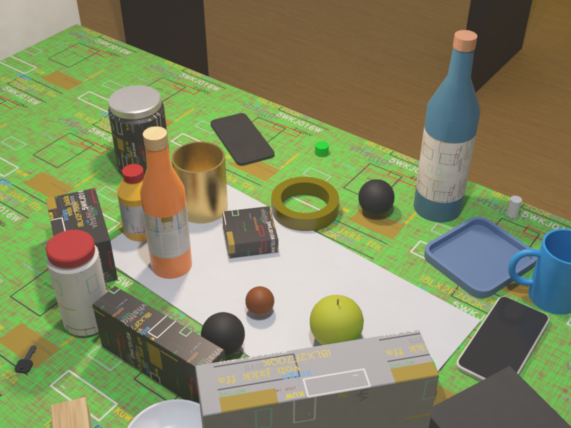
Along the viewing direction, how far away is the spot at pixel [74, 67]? 158.1 cm
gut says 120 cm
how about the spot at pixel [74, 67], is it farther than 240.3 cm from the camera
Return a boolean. false
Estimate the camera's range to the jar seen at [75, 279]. 96.5 cm
